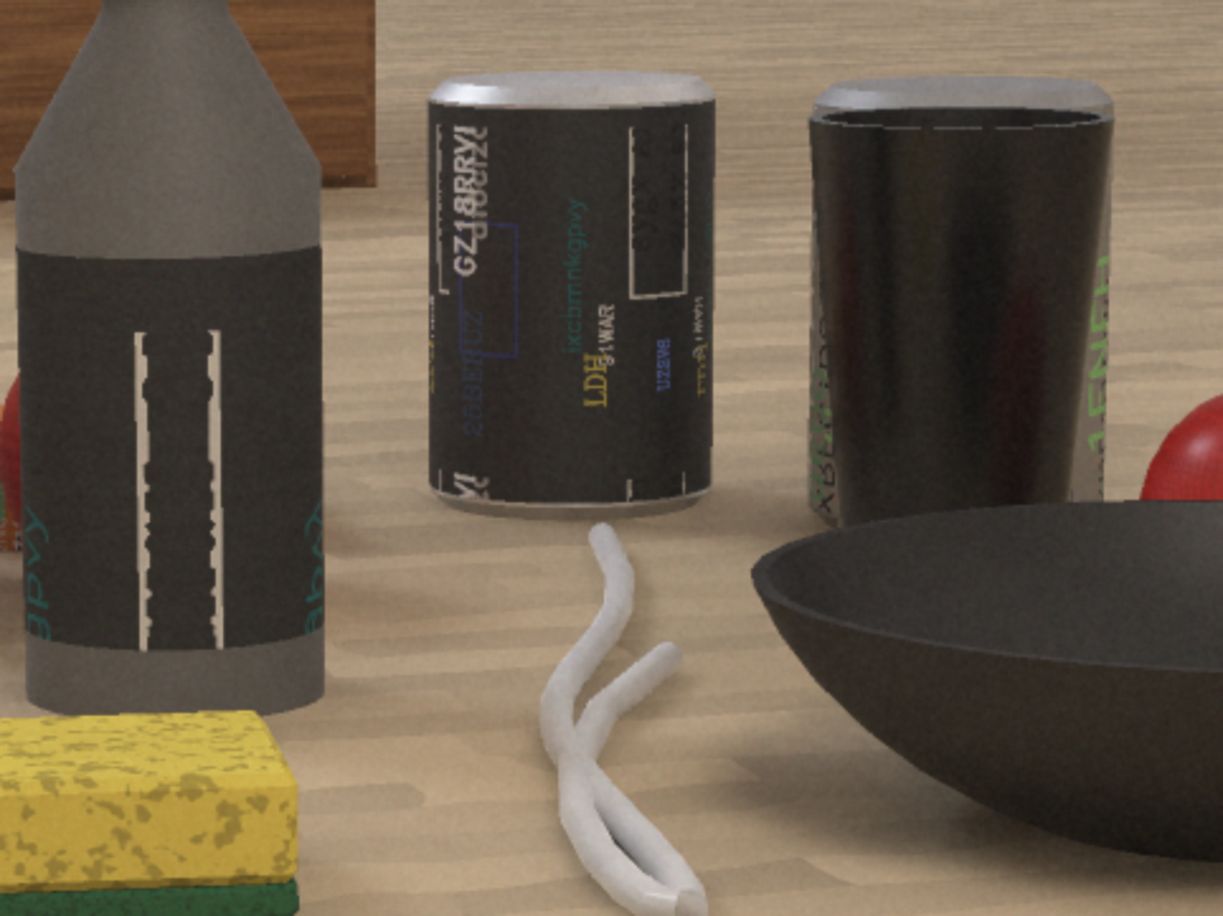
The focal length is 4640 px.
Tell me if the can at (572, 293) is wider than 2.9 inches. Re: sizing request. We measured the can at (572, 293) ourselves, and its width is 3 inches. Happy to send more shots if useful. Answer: Yes.
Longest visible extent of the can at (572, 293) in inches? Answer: 4.7 inches.
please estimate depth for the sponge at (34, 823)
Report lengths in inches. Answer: 32.1 inches.
